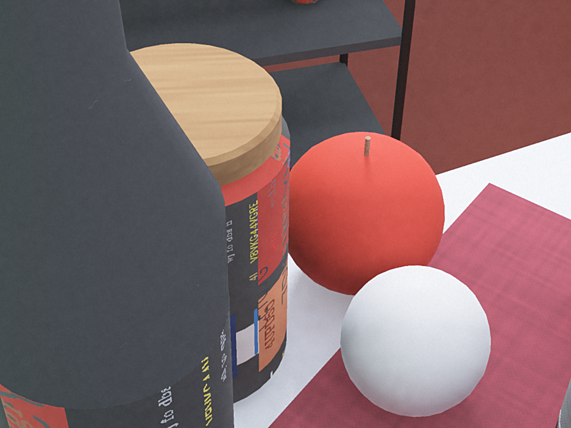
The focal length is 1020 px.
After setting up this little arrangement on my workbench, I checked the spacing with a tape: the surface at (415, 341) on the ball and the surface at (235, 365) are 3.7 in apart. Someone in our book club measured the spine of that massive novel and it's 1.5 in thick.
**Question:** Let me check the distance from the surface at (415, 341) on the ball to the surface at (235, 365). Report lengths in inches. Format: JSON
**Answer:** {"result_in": 3.7}

